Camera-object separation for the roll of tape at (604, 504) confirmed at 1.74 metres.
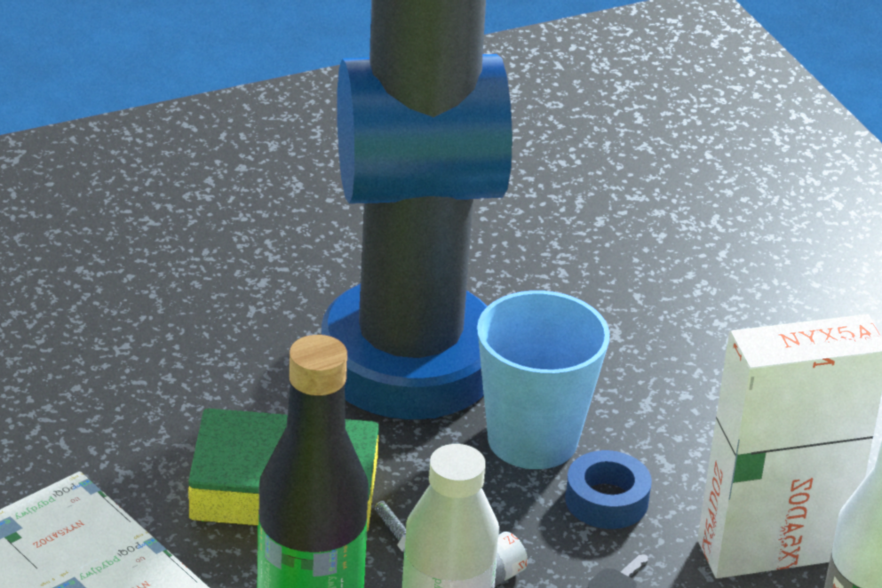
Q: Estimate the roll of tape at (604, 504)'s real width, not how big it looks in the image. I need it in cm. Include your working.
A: Distance from the camera = 174.0 cm (as stated)
Edge pixels: (567, 484), (649, 494)
Apparent size = √((649 − 567)² + (494 − 484)²) = 83 px
Focal length ≈ 2720 px
Actual size = distance from the camera × apparent size / focal length = 174.0 × 83 / 2720 = 5.3 cm
